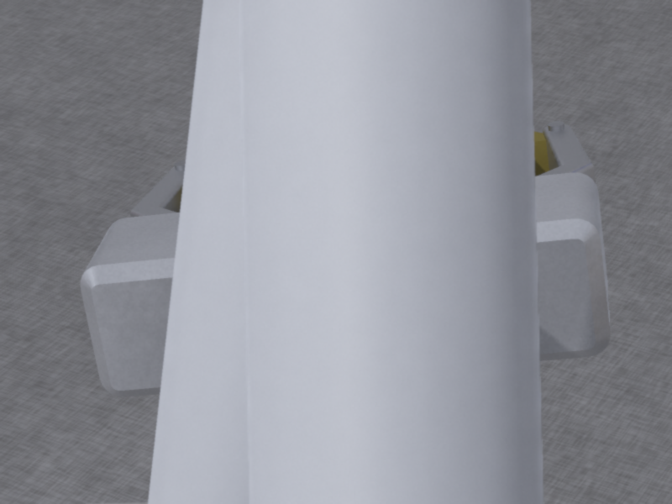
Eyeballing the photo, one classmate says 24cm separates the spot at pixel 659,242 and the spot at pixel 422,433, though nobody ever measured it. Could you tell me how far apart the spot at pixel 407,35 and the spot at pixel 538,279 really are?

around 20.7cm

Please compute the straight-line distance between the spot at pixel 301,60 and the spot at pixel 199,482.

around 7.8cm

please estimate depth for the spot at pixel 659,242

around 204.4cm

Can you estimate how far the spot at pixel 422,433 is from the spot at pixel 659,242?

around 180.6cm

